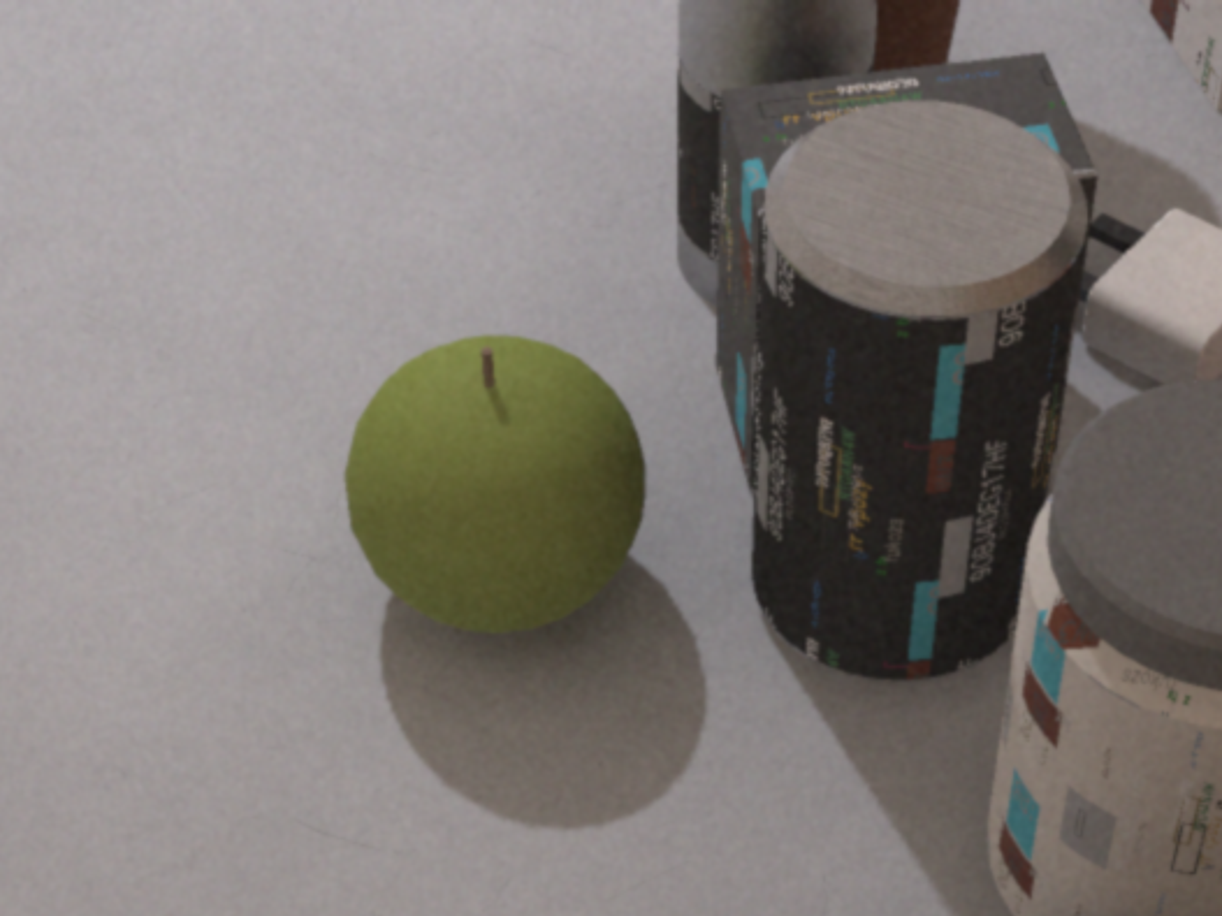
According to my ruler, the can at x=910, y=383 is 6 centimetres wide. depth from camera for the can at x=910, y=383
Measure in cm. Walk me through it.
Actual size = 6.0 cm (as stated)
Edge pixels: (759, 379), (1059, 404)
Size in the image = √((1059 - 759)² + (404 - 379)²) = 301 px
Focal length ≈ 2740 px
Depth = focal length × actual size / size in the image = 2740 × 6.0 / 301 = 54.6 cm
